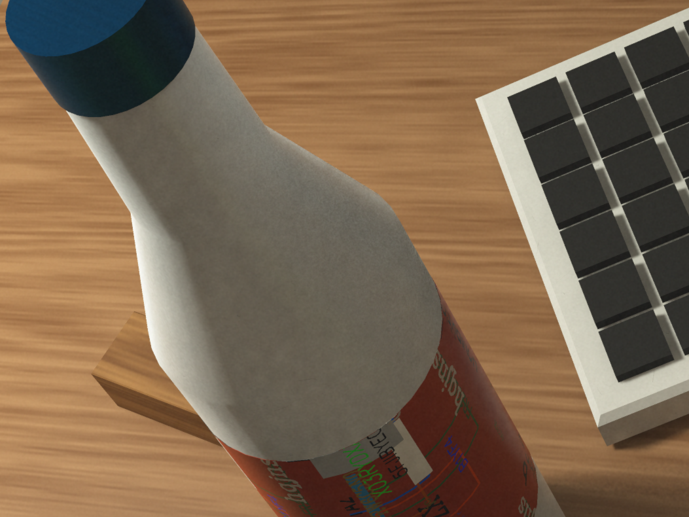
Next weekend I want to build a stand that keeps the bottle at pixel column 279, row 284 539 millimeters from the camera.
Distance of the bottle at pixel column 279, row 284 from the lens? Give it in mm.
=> roughly 393 millimeters
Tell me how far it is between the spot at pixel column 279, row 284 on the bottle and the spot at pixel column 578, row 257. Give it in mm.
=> roughly 180 millimeters
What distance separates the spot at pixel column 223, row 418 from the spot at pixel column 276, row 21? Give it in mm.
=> roughly 289 millimeters
